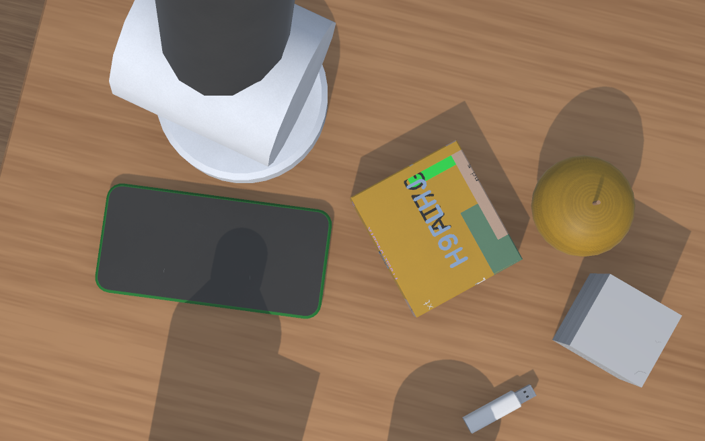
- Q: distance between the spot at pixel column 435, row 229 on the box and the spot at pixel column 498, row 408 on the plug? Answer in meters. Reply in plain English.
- I'd say 0.125 m.
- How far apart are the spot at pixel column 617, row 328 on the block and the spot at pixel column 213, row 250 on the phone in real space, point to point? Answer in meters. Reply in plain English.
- Roughly 0.264 m in a straight line.
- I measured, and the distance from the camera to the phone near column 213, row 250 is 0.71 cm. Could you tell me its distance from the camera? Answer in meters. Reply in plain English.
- About 0.715 m, going by the photo. Is 0.71 cm a typo?
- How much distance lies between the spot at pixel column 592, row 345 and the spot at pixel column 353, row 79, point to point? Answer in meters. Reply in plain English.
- I'd say 0.235 m.
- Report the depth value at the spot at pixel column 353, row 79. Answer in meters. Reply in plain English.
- Estimated at 0.731 m.
